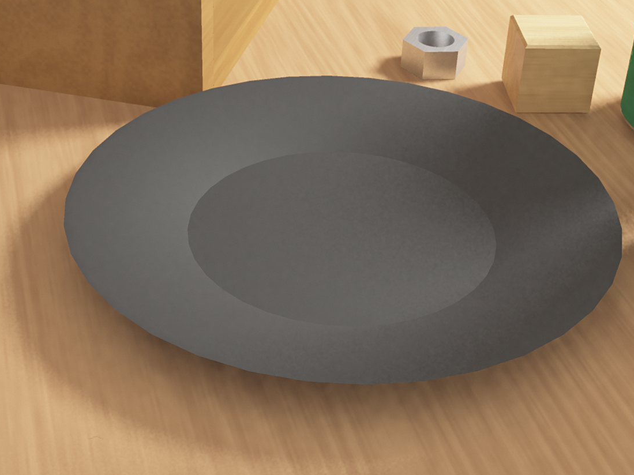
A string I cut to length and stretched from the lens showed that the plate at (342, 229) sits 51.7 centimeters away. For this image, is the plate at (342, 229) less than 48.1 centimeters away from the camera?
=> No
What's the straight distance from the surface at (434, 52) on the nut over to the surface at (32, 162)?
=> Approx. 22 centimeters
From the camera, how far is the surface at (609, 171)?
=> Approx. 57.6 centimeters
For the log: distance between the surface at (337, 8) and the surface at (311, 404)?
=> Approx. 35.2 centimeters
